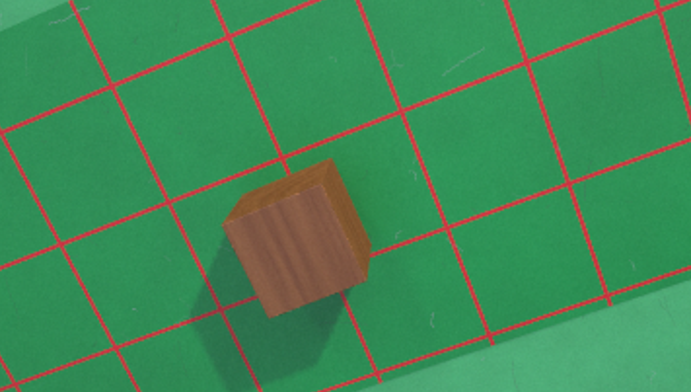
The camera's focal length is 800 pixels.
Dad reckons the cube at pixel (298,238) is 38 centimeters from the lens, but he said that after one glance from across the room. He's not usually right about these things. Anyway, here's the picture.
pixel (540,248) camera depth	35.5 centimeters
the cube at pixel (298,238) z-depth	31.5 centimeters
